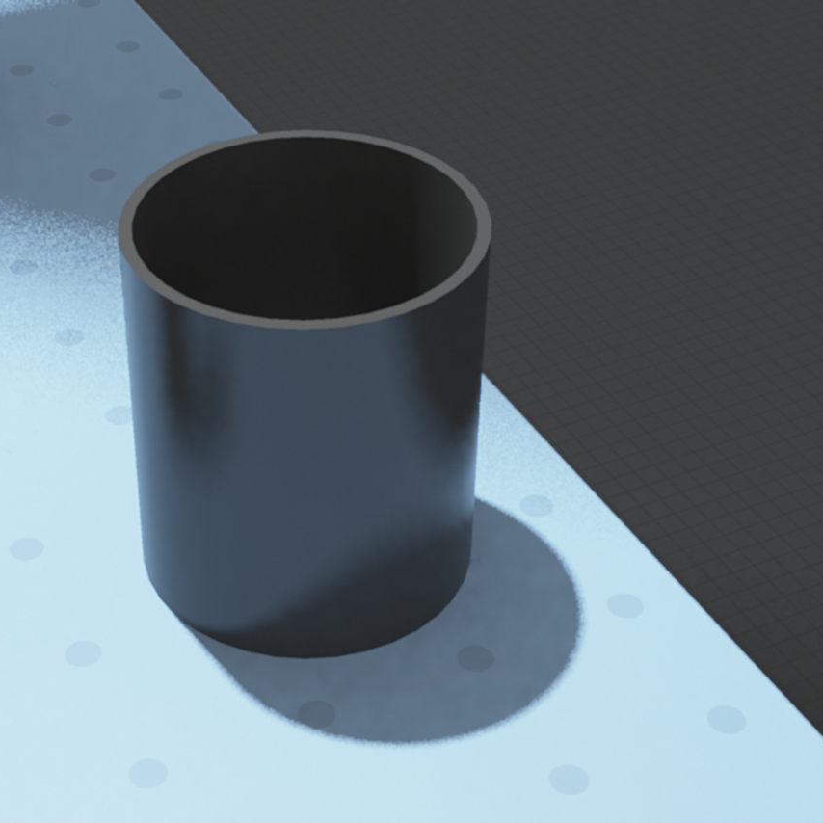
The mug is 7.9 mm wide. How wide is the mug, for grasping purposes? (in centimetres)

That 7.9 mm doesn't fit this picture. I'd estimate 7.9cm.

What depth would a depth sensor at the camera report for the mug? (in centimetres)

40.3cm

